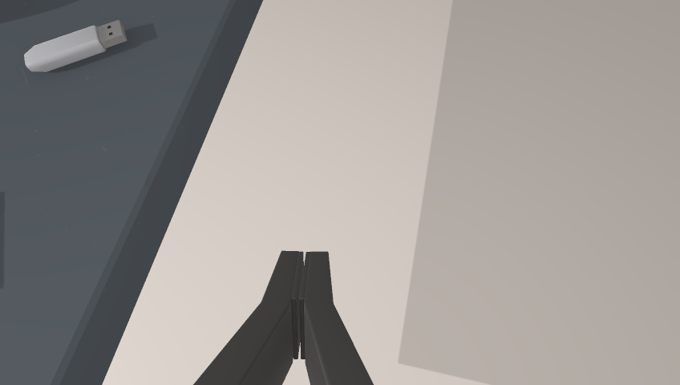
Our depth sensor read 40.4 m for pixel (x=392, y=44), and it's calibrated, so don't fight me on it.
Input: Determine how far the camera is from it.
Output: I think there's been a mix-up: it looks like 40.4 inches, not 40.4 m.
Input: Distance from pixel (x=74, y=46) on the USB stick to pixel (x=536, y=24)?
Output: Approximately 42.2 inches
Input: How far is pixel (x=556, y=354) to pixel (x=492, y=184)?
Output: Approximately 12.8 inches
